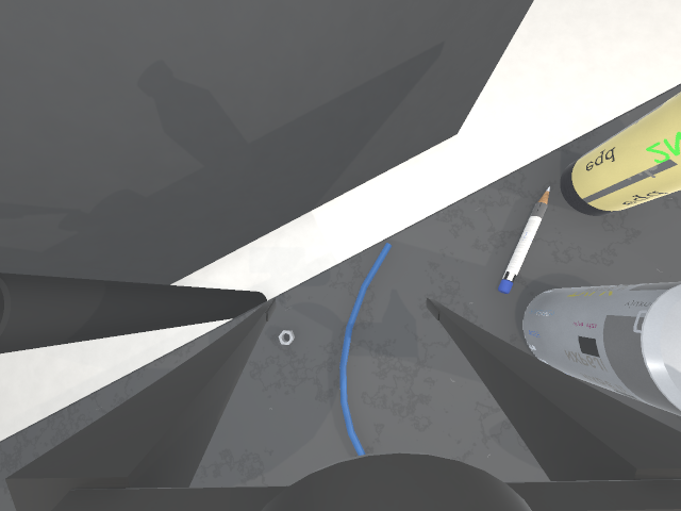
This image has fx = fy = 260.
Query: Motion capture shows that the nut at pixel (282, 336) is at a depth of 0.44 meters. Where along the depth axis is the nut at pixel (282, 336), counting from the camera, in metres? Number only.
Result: 0.44
